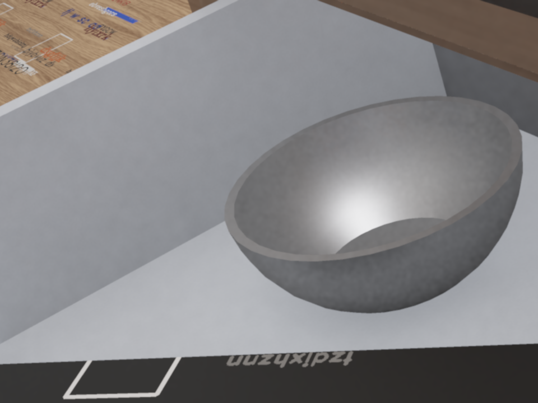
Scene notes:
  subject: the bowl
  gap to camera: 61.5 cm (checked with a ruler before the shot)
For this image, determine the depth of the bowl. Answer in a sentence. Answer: Along the camera's viewing axis, the bowl is 61.5 cm out.
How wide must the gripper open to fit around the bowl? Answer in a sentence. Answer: The physical width of the bowl comes out to 11.3 cm.
